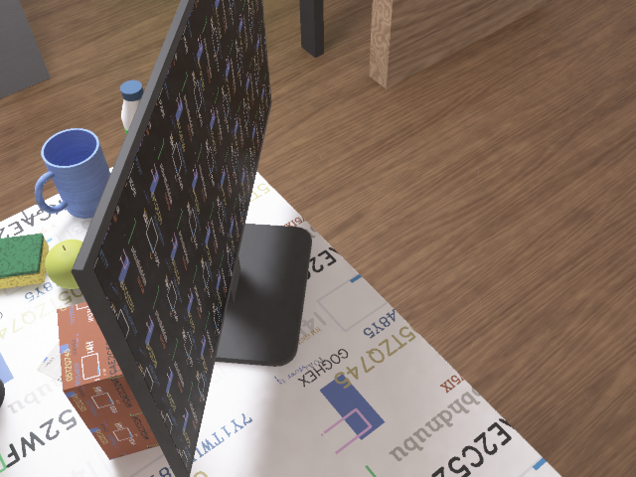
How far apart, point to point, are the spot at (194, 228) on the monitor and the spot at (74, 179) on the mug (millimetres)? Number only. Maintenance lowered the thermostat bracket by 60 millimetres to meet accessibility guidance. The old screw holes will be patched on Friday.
385
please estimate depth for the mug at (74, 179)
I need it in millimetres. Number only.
935
